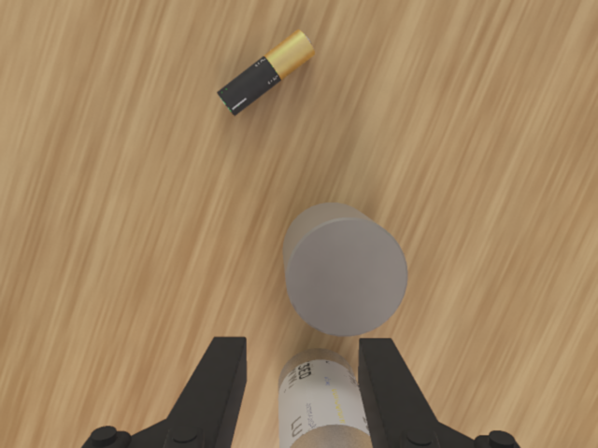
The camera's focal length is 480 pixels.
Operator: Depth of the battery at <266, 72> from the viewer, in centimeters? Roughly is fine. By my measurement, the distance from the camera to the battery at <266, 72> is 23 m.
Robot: 23 m can't be right. It looks like about 23 cm.
